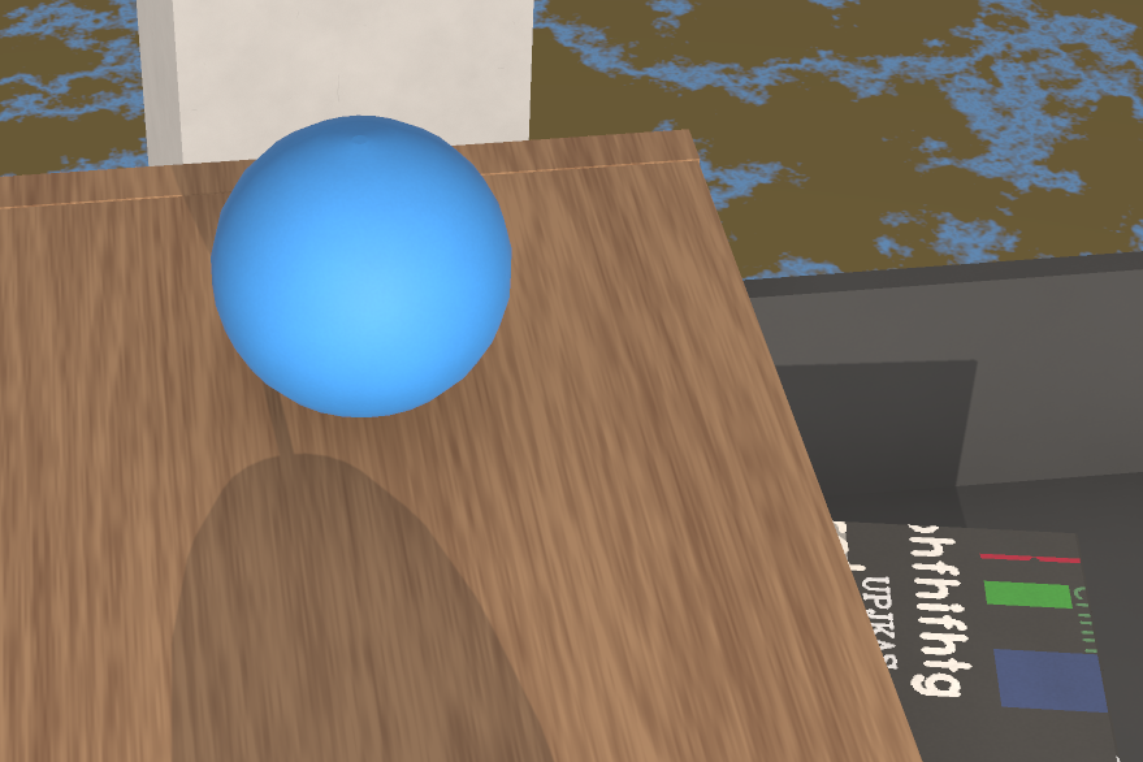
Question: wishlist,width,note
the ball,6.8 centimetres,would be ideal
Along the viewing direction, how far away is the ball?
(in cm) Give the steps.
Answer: Actual span ≈ 6.5 cm
Endpoints: (211, 266), (510, 266)
Span in the image = 510 − 211 = 299 px
Focal length ≈ 2590 px
Distance = focal length × actual span / span in the image = 2590 × 6.5 / 299 = 56.3 cm
